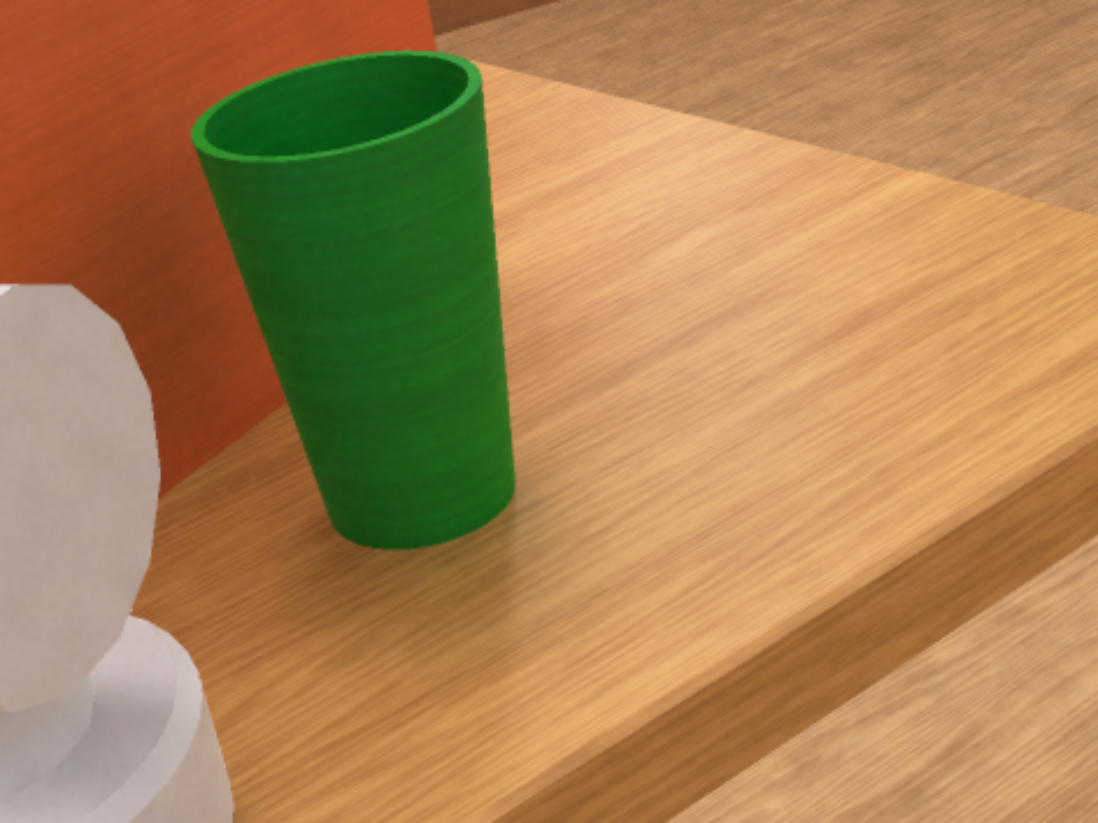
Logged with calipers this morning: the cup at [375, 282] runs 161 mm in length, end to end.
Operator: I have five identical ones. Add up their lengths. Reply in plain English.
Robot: It works out to 805 mm.
